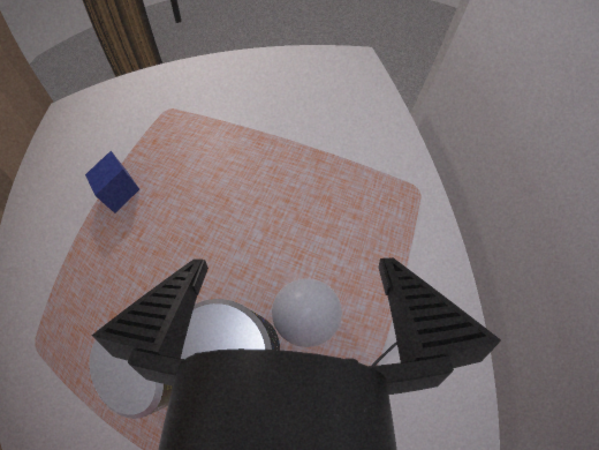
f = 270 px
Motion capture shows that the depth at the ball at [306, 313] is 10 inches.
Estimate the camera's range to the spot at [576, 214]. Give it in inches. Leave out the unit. 12.1
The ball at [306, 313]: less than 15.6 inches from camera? Yes
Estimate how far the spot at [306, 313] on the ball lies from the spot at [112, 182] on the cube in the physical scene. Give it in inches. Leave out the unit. 13.5
